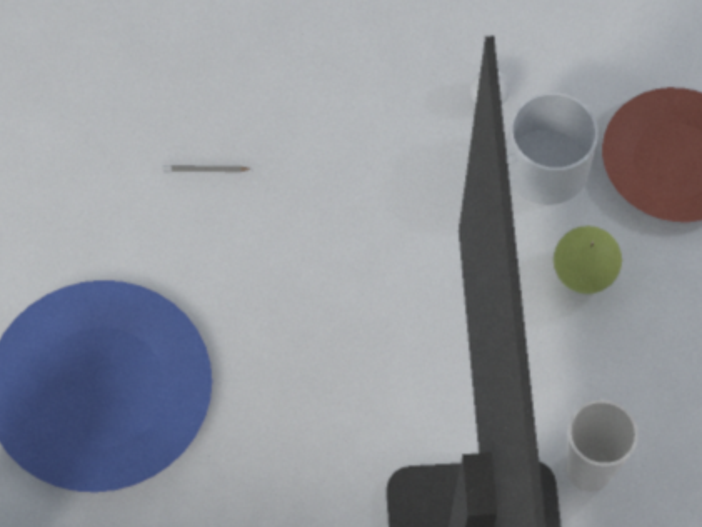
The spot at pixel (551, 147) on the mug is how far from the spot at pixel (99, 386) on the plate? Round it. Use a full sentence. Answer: The 3D distance between the spot at pixel (99, 386) on the plate and the spot at pixel (551, 147) on the mug comes to 0.5 m.
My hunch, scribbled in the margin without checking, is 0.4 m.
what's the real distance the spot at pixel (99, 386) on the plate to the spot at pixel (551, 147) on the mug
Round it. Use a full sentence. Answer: The direct distance between the spot at pixel (99, 386) on the plate and the spot at pixel (551, 147) on the mug works out to 0.5 m.
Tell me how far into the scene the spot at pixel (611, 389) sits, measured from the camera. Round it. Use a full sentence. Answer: The spot at pixel (611, 389) has a depth from the camera of 2 m.
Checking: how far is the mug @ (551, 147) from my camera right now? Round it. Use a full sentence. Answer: In camera coordinates, the mug @ (551, 147) has a depth of 2.1 m.
